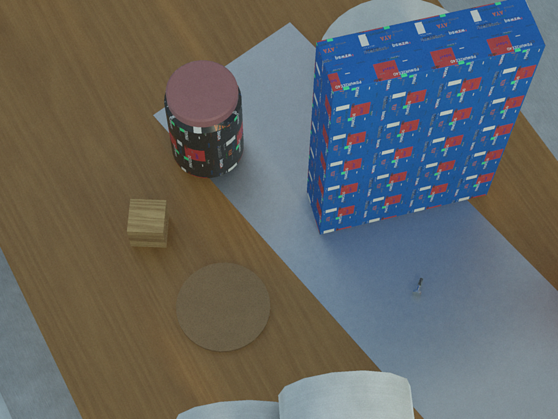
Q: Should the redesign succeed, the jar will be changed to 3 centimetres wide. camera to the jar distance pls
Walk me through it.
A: True span ≈ 7.9 cm
Opposite edges: (167, 120), (242, 117)
Span in pixels = sqrt((242 - 167)^2 + (120 - 117)^2) = 75 px
Focal length ≈ 1100 px
Distance from the camera = focal length * true span / span in pixels = 1100 * 7.9 / 75 = 115.9 cm
